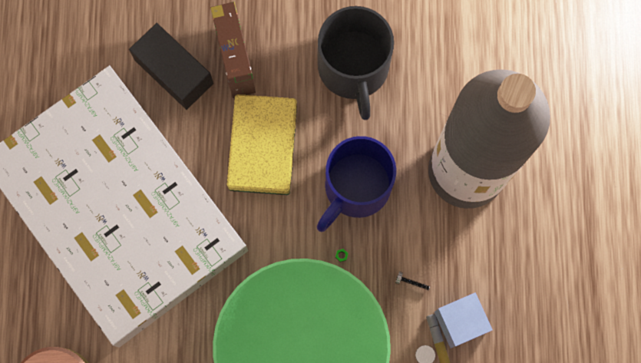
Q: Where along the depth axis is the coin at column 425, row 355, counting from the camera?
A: The camera is 1.163 m from the coin at column 425, row 355.
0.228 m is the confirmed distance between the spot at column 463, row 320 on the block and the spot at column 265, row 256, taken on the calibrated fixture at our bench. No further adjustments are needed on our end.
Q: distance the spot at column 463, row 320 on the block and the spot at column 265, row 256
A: That's given as 0.228 m.
